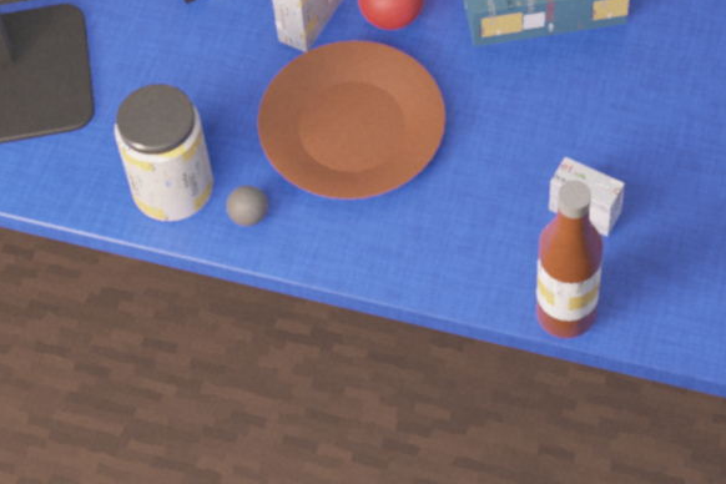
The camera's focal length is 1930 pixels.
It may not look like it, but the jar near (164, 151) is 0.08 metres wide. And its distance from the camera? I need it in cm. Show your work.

Physical span ≈ 8.0 cm (your figure)
Edge pixels: (123, 163), (204, 140)
Span in pixels = √((204 − 123)² + (163 − 140)²) = 84 px
Distance = focal length × physical span / span in pixels = 1930 × 8.0 / 84 = 183.8 cm
